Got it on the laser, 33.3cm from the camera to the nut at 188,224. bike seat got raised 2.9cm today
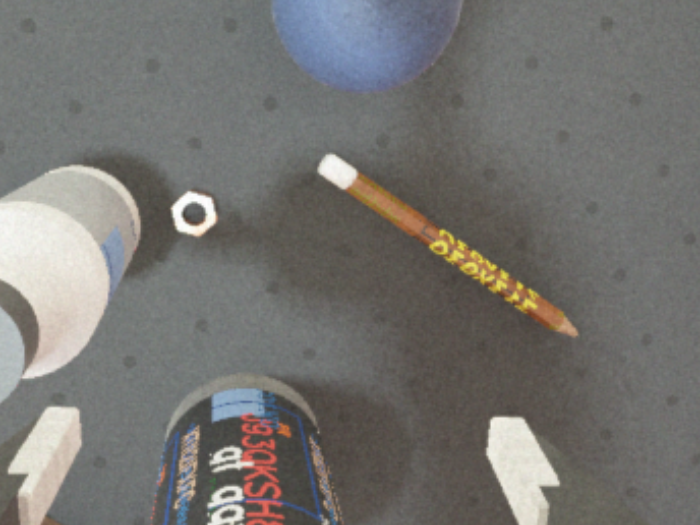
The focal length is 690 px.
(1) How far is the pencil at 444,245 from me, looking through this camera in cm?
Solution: The depth is 35.7 cm.
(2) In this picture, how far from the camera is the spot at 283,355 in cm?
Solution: 36.9 cm.
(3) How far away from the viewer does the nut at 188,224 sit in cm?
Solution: The stated value is 33.3 cm.
